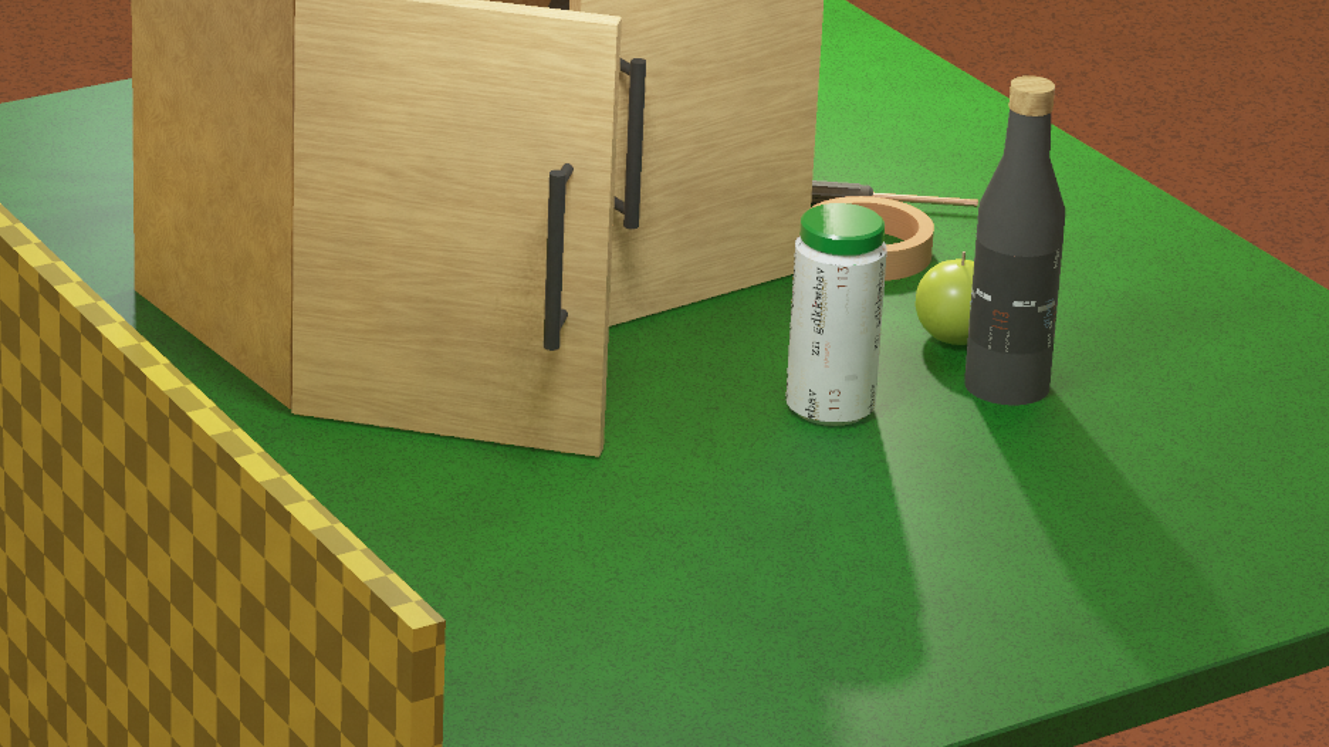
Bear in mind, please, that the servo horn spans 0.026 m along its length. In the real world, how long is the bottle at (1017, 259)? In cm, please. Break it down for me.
Distance from the camera: about 281.3 cm
Opposite edges: (1005, 404), (1033, 77)
Apparent size = sqrt((1033 - 1005)^2 + (404 - 77)^2) = 328 px
Focal length: about 4080 px
Physical size = distance from the camera * apparent size / focal length = 281.3 * 328 / 4080 = 22.6 cm
